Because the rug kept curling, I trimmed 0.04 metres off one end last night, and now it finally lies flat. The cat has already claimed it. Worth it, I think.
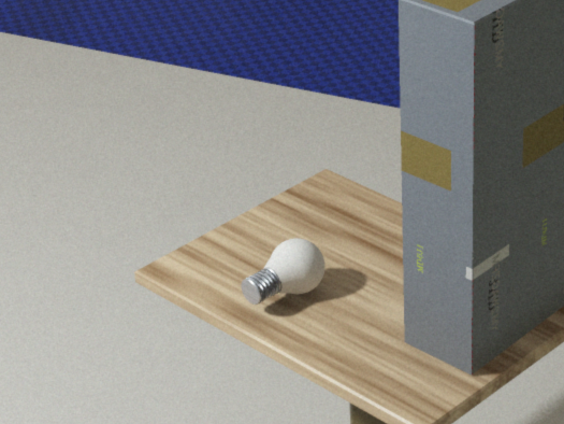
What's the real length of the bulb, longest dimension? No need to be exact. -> 0.04 metres
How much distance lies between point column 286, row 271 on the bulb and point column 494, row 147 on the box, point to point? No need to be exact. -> 0.14 metres
